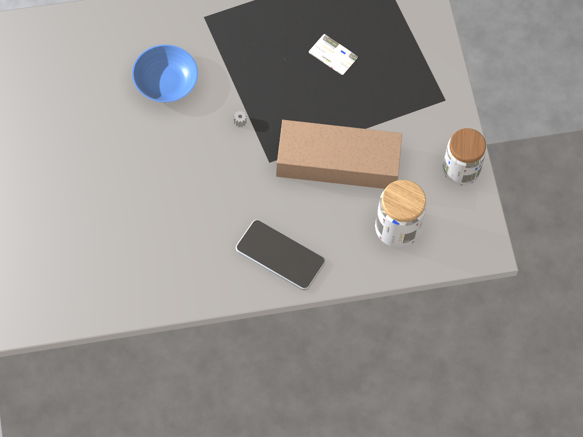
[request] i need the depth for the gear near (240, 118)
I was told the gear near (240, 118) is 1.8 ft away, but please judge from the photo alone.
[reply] roughly 11.4 ft
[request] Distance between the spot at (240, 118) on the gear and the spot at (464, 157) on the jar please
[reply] roughly 1.5 ft
